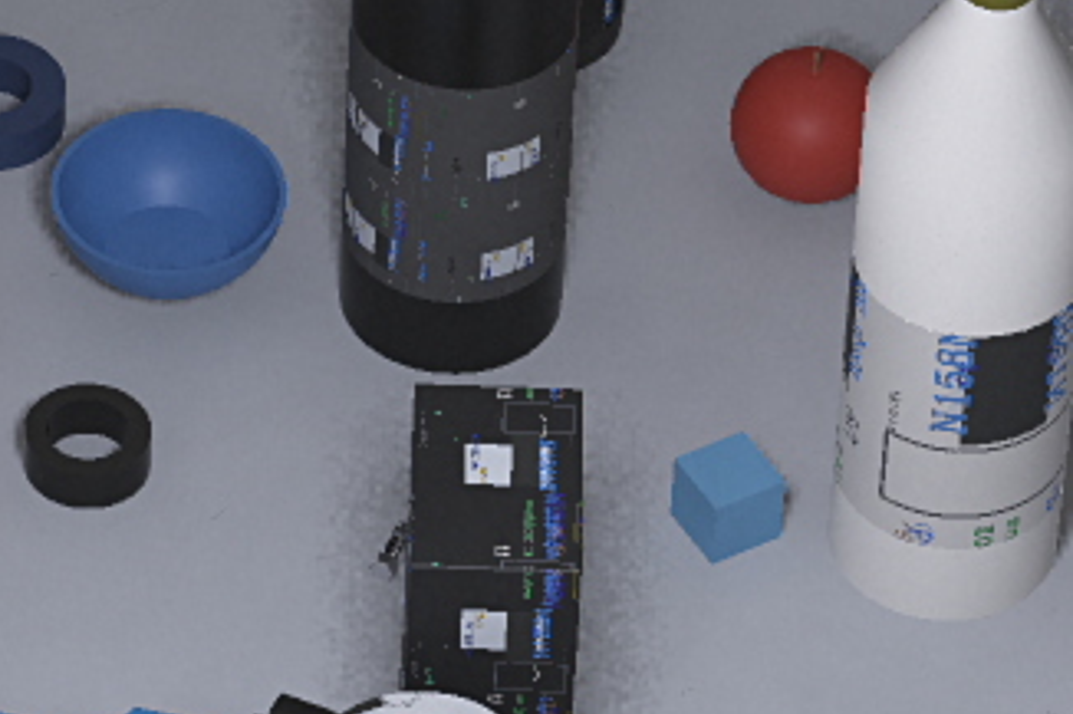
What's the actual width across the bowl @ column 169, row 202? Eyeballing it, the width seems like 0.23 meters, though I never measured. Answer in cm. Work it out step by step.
Distance: about 435.1 cm
Edge pixels: (54, 204), (284, 204)
Size in the image = 284 - 54 = 230 px
Focal length: about 11010 px
True size = distance * size in the image / focal length = 435.1 * 230 / 11010 = 9.1 cm
